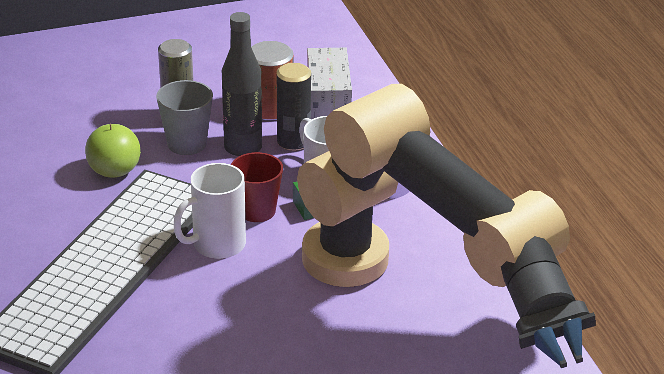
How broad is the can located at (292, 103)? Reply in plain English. It's about 0.05 m across.
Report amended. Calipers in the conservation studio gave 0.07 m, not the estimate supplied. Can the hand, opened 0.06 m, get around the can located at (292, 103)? no
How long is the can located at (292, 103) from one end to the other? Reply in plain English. 0.19 m.
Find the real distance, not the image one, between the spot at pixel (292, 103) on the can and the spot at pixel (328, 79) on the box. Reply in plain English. Straight line: 0.15 m.
